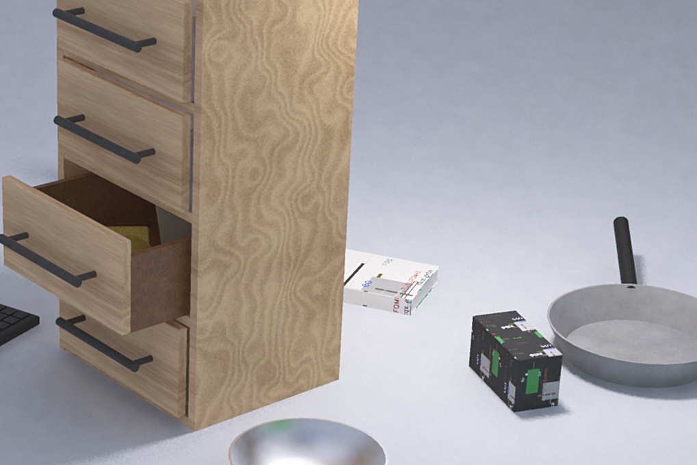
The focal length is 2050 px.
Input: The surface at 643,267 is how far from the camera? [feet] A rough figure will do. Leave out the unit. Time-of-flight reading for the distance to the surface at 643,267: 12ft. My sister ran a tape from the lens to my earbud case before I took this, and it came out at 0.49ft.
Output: 12
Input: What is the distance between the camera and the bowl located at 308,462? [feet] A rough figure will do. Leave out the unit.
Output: 10
